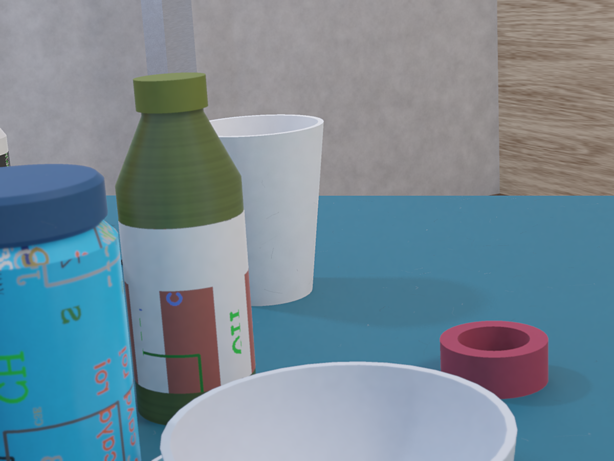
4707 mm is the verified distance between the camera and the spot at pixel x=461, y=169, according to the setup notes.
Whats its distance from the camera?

4707 mm

